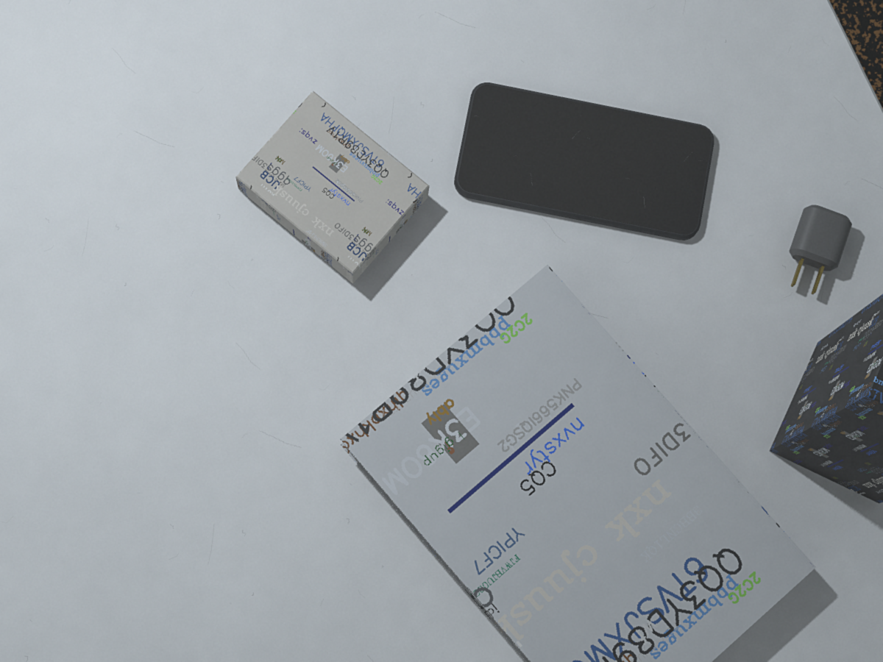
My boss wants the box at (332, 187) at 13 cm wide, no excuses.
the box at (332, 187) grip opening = 9 cm
